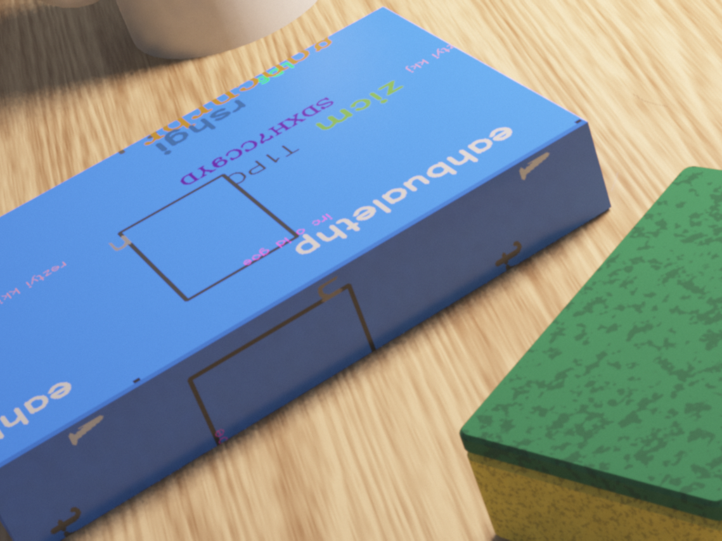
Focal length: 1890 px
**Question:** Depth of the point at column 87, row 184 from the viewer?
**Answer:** 603 millimeters

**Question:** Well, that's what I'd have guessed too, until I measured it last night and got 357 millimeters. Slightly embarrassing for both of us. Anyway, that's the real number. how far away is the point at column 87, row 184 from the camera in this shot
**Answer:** 357 millimeters

